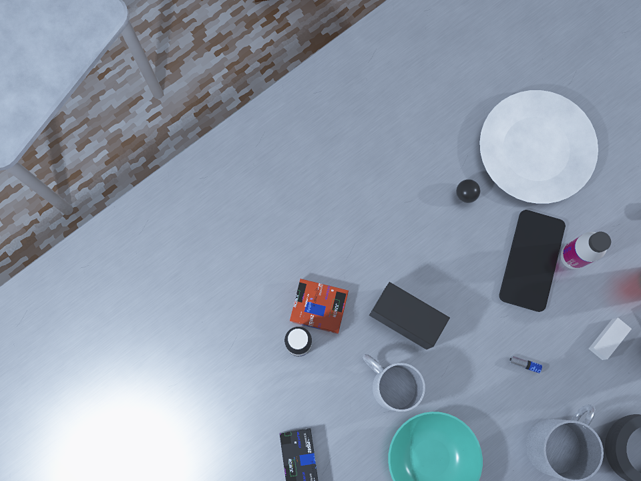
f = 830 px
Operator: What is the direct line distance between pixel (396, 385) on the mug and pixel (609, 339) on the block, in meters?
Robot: My estimate is 0.35 m.
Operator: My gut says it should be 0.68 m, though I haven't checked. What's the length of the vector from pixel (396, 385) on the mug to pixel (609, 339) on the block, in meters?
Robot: I'd say 0.35 m.
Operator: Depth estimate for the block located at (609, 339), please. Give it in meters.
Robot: It's 1.34 m away.
